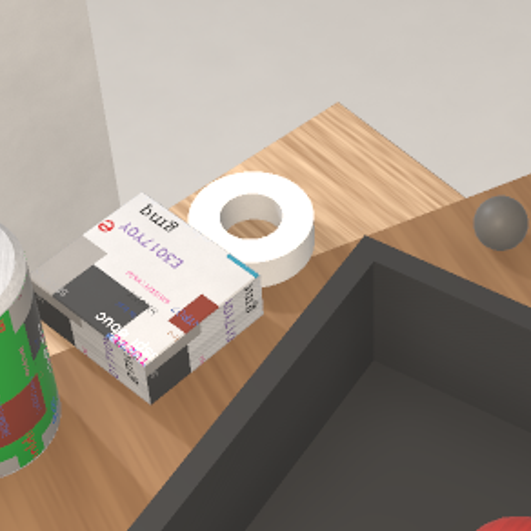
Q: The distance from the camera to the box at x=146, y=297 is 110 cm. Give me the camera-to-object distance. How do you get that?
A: Distance = 110.0 cm (given)
There's nothing to calculate: the depth is 110.0 cm.
